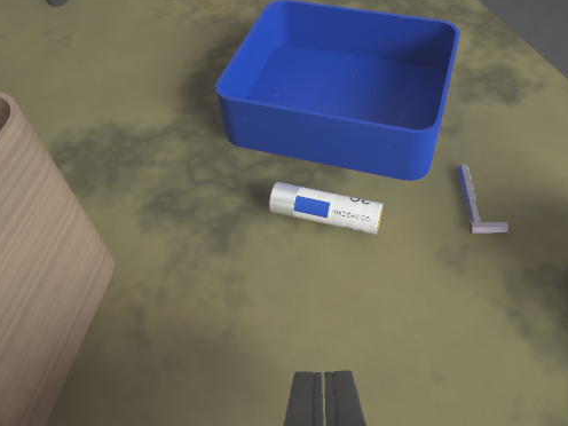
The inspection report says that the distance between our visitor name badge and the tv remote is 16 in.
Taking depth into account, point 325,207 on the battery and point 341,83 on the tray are 3.9 in apart.
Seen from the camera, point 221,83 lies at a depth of 9.9 in.
